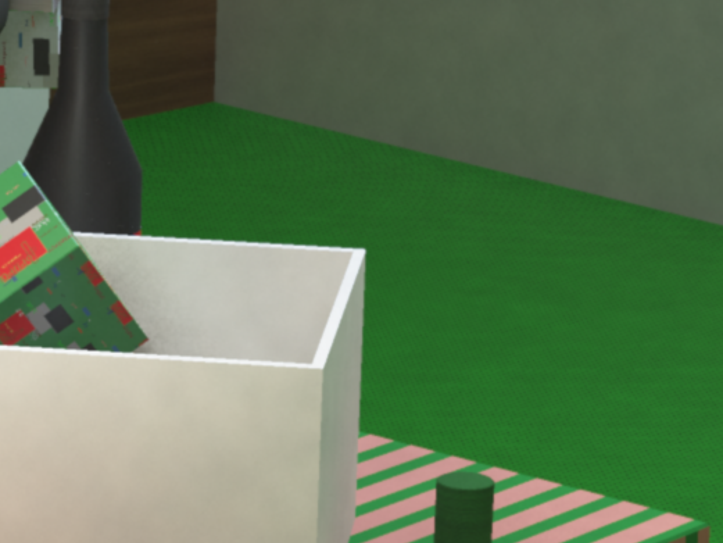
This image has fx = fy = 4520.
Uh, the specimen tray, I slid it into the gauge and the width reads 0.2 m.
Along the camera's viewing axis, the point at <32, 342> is 2.6 m out.
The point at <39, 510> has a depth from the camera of 2.5 m.
